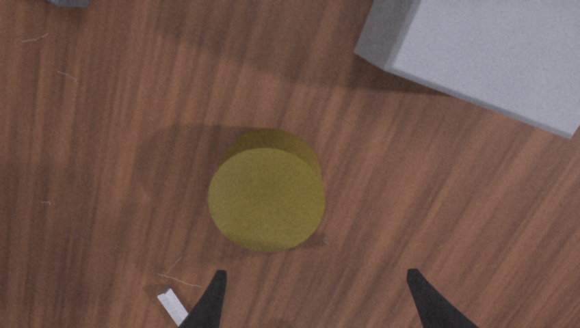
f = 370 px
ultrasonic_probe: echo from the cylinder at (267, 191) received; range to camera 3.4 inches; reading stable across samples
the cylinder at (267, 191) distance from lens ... 3.4 inches
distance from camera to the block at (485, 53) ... 2.2 inches
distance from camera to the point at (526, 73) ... 2.3 inches
